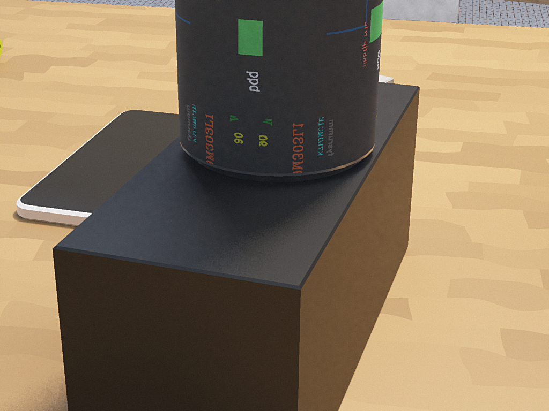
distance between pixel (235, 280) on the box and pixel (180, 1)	4.2 inches
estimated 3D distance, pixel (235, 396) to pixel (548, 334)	6.5 inches
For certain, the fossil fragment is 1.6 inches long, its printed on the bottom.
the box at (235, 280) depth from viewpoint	11.3 inches
